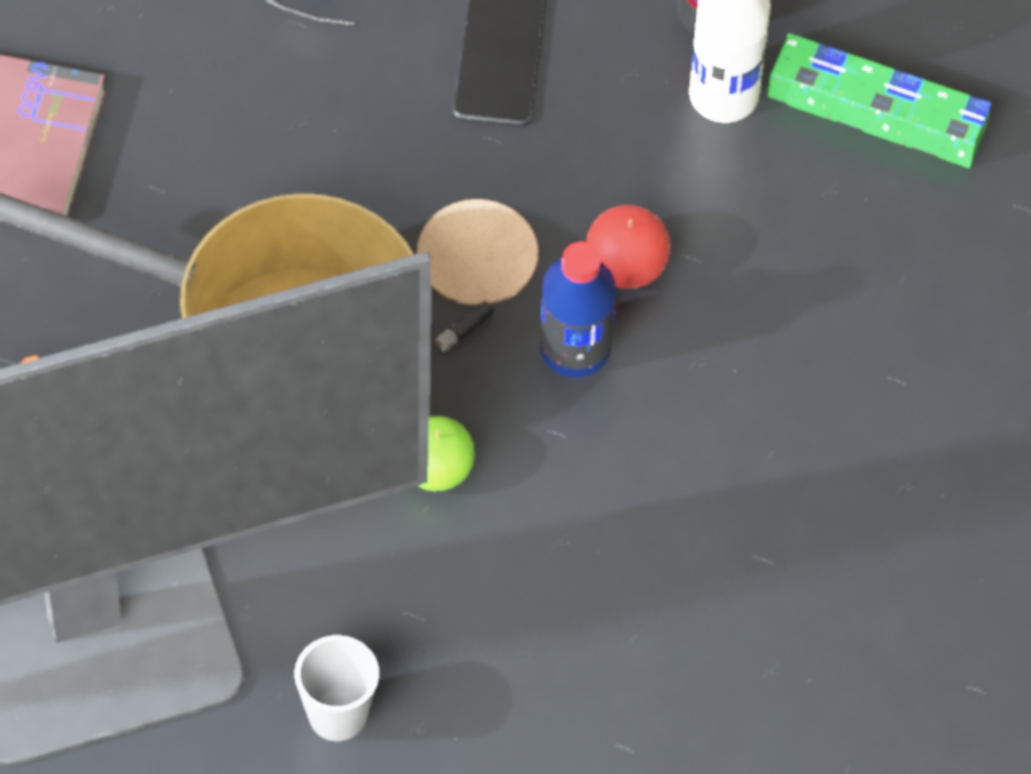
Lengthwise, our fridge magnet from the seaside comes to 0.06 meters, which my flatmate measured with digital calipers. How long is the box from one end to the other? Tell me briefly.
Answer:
It's about 0.19 meters long.
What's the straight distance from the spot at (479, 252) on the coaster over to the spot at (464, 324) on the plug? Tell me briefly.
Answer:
Roughly 0.08 meters in a straight line.
